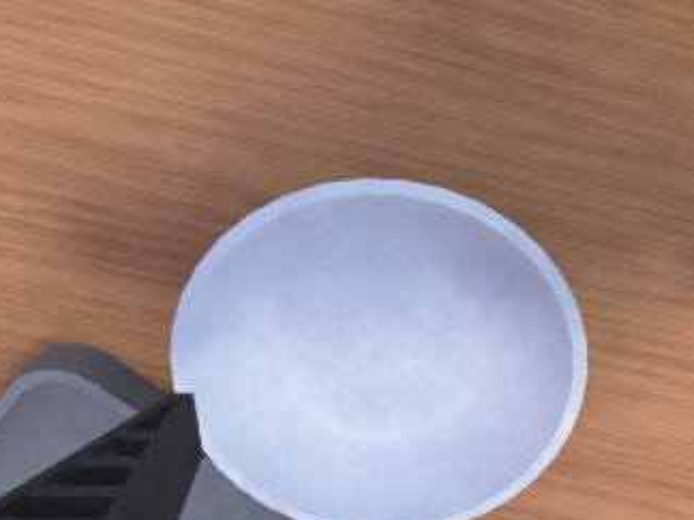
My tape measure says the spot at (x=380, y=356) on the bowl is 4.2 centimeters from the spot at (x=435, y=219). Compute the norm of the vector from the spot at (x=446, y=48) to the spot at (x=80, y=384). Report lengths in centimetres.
11.8 centimeters
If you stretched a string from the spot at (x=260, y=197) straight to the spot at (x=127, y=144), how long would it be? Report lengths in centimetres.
3.2 centimeters
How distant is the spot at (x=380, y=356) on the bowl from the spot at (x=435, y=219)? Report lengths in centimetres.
4.2 centimeters
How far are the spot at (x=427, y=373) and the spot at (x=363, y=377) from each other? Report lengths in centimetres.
1.7 centimeters
